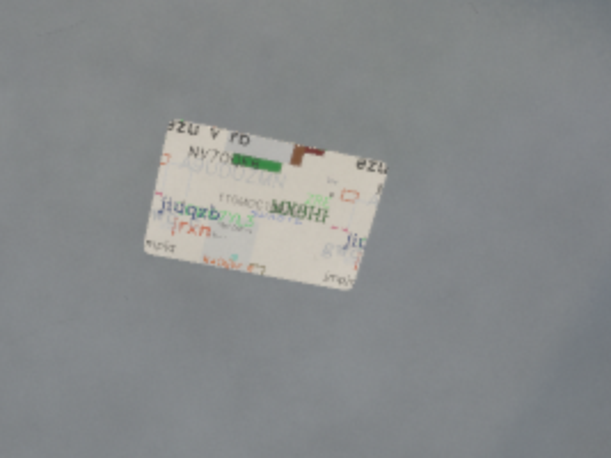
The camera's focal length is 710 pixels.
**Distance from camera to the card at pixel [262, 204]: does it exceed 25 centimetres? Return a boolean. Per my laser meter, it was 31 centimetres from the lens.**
true

